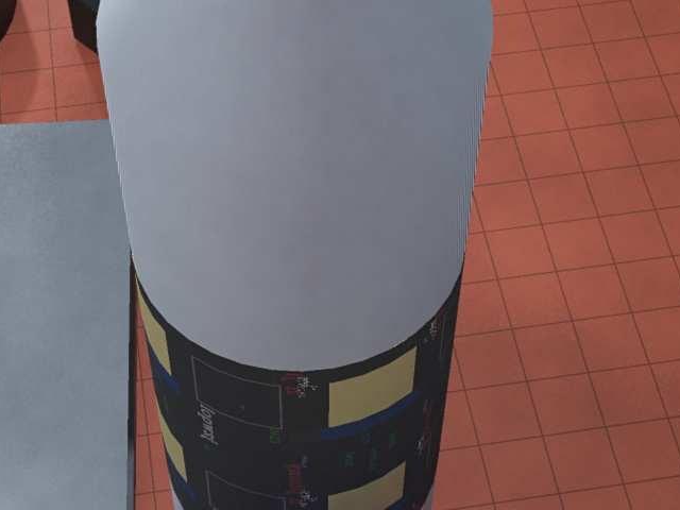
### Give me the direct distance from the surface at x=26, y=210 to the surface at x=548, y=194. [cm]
20.5 centimeters.

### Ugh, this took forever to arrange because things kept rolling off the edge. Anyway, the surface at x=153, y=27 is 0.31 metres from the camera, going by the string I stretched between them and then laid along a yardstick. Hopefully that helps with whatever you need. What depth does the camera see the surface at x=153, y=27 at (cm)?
31 centimeters.

